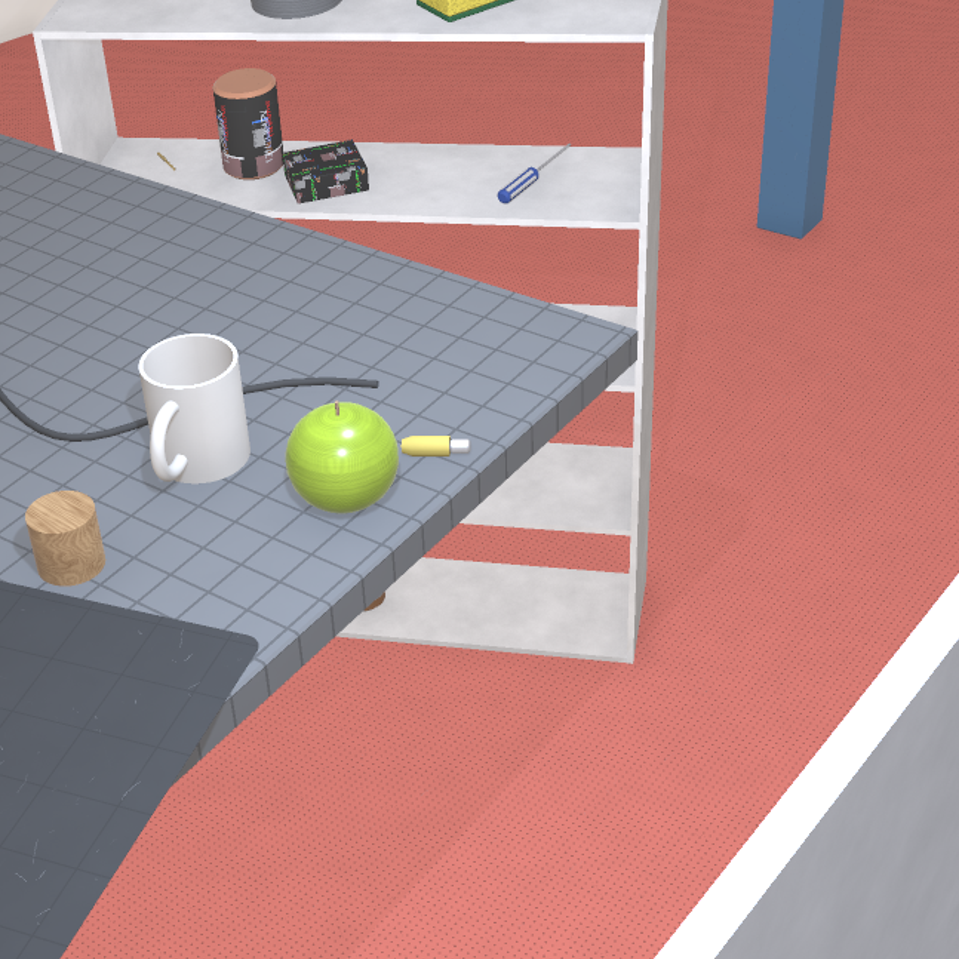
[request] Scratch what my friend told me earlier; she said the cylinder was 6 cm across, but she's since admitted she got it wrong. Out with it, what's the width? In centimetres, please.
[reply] 4
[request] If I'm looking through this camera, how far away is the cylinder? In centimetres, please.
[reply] 118
